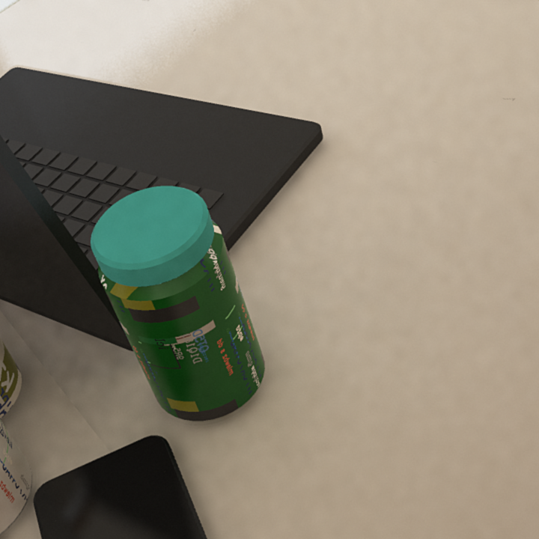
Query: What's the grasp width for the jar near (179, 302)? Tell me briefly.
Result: roughly 6 cm
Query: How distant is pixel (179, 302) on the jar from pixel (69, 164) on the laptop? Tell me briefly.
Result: Approximately 28 cm.
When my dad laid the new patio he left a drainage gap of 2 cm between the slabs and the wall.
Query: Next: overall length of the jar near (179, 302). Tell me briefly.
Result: Estimated 13 cm.
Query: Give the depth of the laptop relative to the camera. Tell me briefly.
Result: The laptop sits about 70 cm away.
